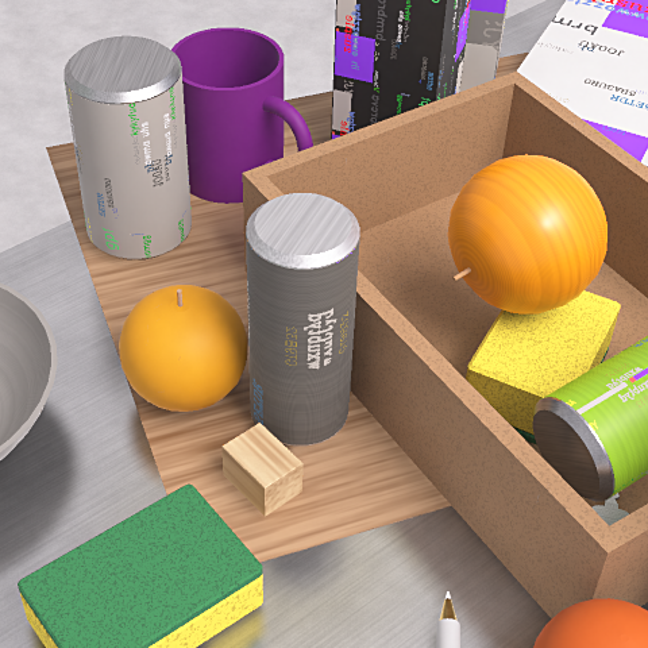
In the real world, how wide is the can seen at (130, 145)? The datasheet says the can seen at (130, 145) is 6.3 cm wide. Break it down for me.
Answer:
Actual size ~ 6.3 cm, as given
There's nothing to calculate: the width is 6.3 cm.
